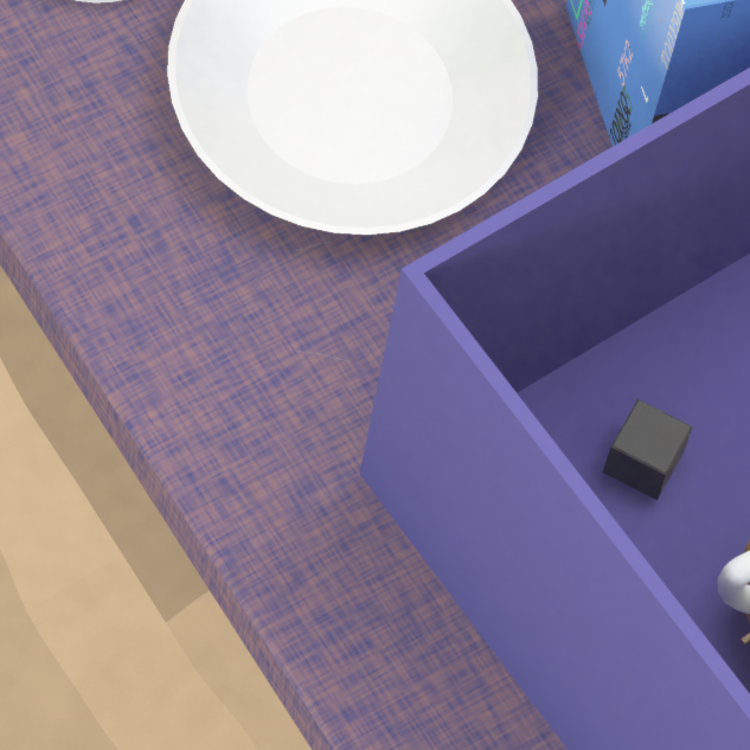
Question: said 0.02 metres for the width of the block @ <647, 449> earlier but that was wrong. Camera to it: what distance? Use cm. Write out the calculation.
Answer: Physical size ≈ 2.6 cm
Endpoints: (617, 433), (676, 464)
Size in pixels = √((676 - 617)² + (464 - 433)²) = 67 px
Focal length ≈ 4350 px
Distance from the camera = focal length × physical size / size in pixels = 4350 × 2.6 / 67 = 168.8 cm
